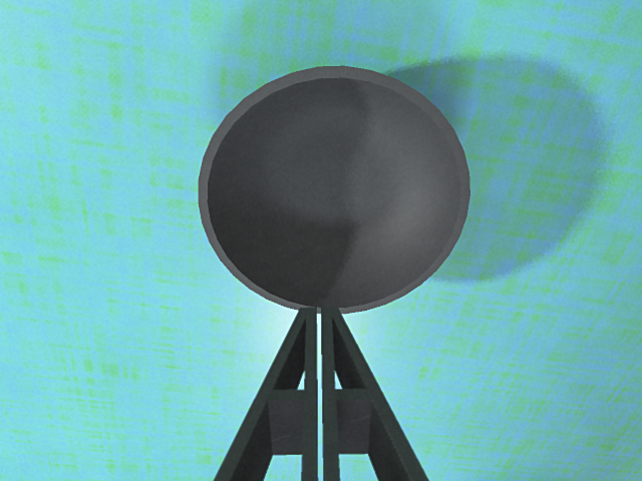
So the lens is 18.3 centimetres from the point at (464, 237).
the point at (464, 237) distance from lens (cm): 18.3
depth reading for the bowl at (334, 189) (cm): 16.8
